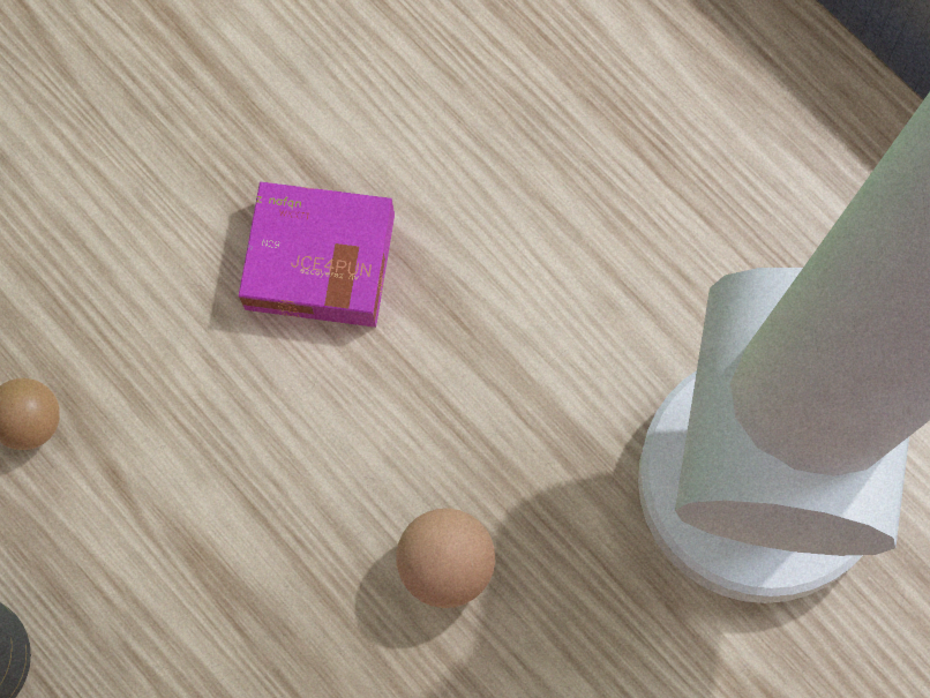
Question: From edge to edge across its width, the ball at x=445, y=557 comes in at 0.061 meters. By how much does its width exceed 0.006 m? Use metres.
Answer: 0.055 m

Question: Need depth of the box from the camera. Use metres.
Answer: 1.208 m

